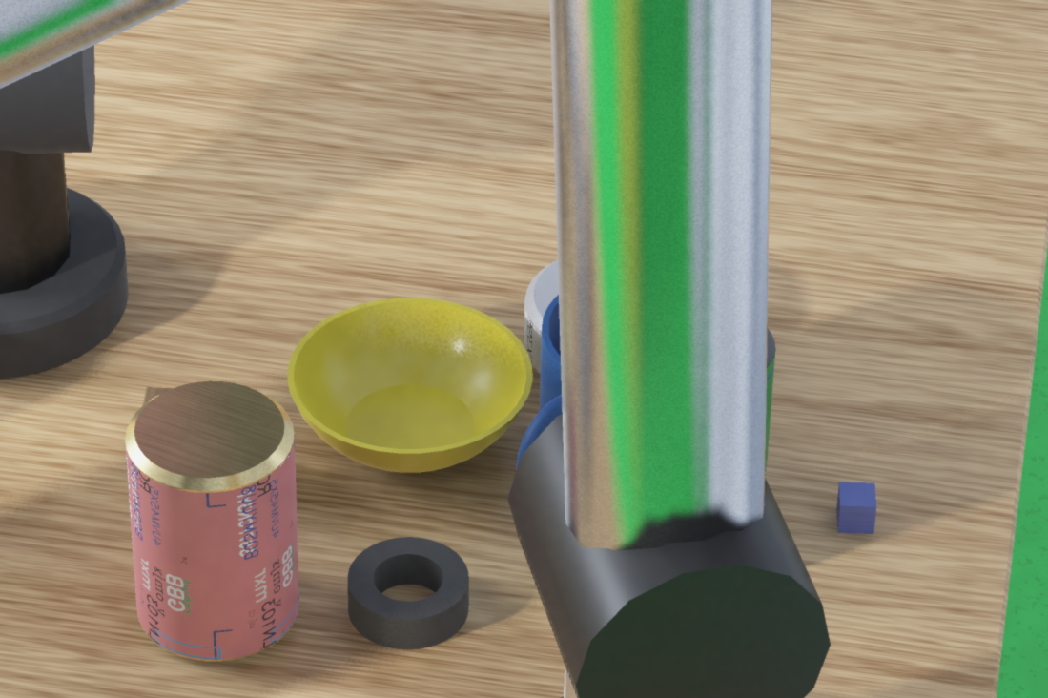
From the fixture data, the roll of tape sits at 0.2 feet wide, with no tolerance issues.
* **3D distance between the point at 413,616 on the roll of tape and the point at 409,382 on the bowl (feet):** 0.7
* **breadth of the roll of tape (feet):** 0.2
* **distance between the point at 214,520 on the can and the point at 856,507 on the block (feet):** 1.2
